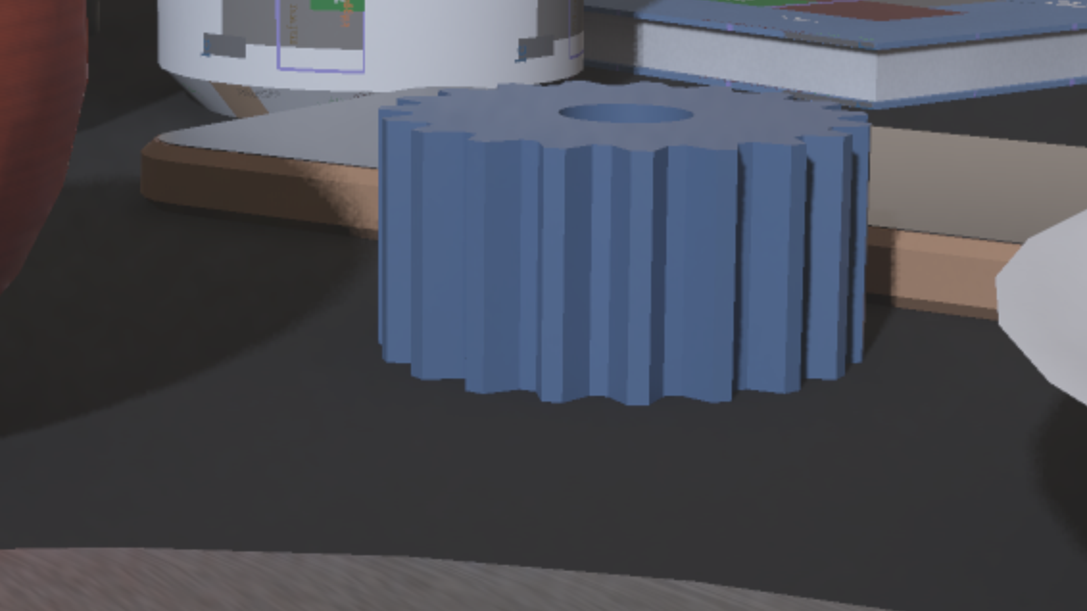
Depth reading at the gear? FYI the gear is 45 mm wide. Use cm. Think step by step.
Real size = 4.5 cm (given)
Edge pixels: (379, 237), (867, 249)
Apparent size = √((867 − 379)² + (249 − 237)²) = 488 px
Focal length ≈ 2780 px
Distance = focal length × real size / apparent size = 2780 × 4.5 / 488 = 25.6 cm
